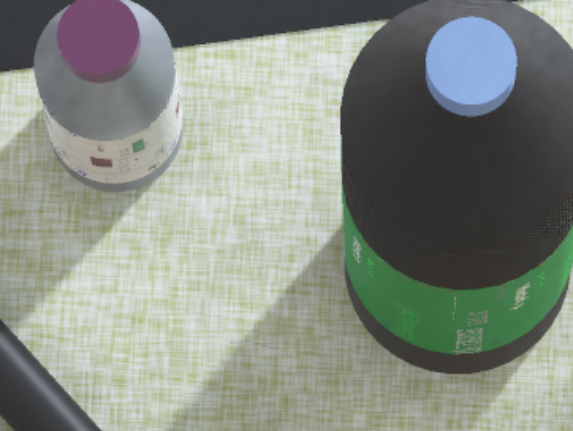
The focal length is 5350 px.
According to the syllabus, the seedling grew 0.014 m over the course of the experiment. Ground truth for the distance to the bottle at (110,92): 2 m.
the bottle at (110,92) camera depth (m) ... 2
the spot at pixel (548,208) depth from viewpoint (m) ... 1.9
